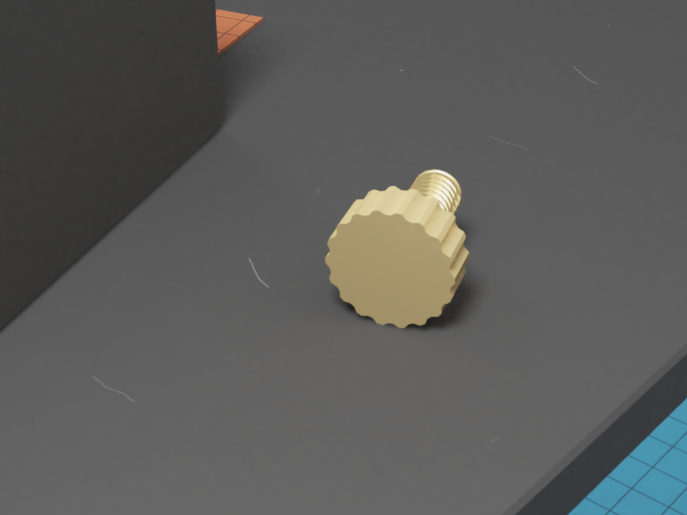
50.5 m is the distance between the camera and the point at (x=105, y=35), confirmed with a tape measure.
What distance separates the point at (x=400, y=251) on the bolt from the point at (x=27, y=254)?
~13.6 centimetres.

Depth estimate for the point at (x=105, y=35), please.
I think there's been a mix-up: it looks like 50.5 centimetres, not 50.5 m.

